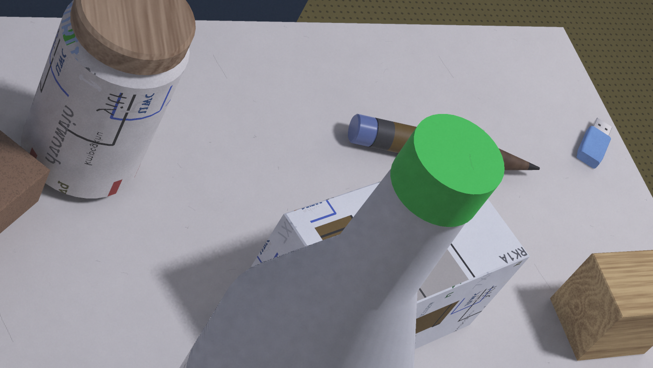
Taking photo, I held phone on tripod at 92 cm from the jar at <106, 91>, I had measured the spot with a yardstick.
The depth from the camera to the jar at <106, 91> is 92 cm.
